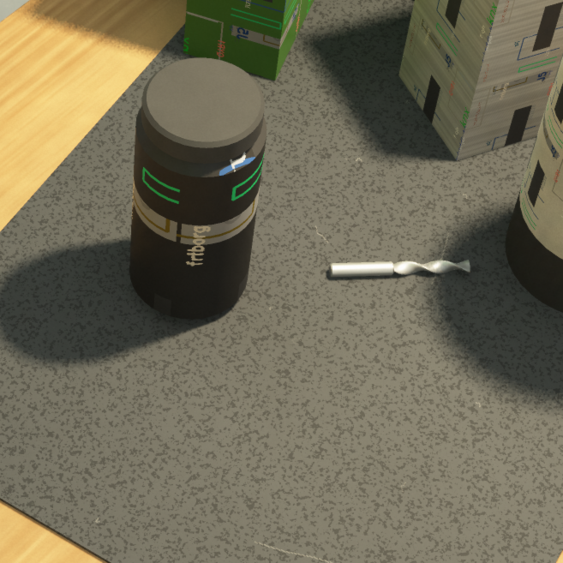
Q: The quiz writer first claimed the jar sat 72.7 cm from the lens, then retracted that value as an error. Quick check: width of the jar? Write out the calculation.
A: Distance from the camera ~ 85.8 cm
Endpoints: (133, 185), (258, 191)
Size in the image = sqrt((258 - 133)**2 + (191 - 185)**2) = 125 px
Focal length ~ 1750 px
Real size = distance from the camera * size in the image / focal length = 85.8 * 125 / 1750 = 6.1 cm
